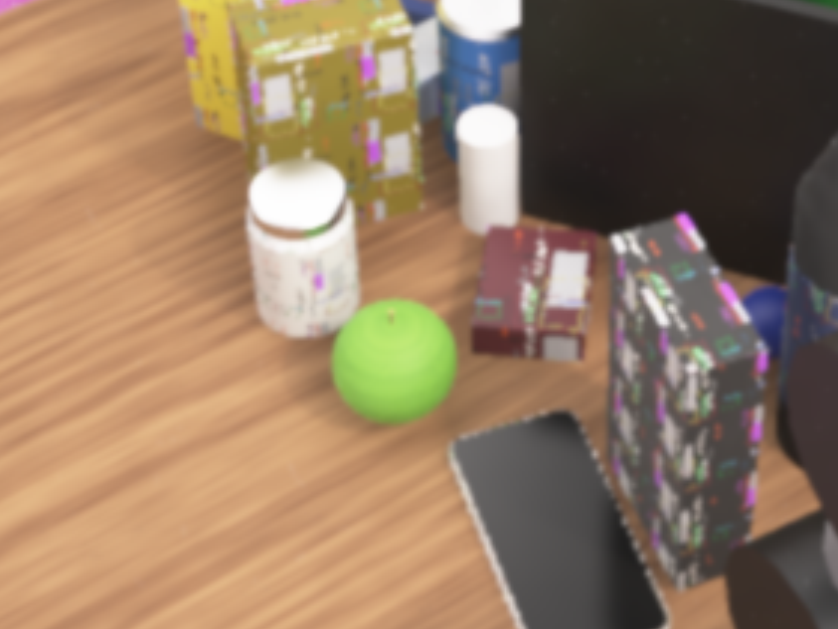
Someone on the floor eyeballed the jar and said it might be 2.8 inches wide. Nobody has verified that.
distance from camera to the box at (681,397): 46.8 inches.
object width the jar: 2.3 inches.
